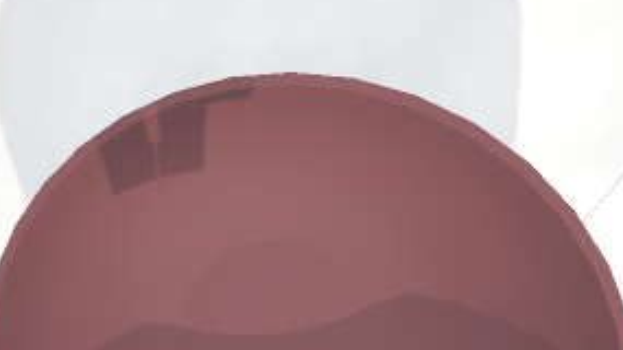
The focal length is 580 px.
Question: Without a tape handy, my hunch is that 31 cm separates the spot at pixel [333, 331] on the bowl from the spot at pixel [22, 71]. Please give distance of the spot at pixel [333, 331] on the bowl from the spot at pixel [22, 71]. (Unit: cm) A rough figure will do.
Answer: 15

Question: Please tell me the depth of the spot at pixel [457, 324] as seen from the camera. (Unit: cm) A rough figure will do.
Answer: 20

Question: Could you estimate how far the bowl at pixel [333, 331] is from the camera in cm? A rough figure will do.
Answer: 21

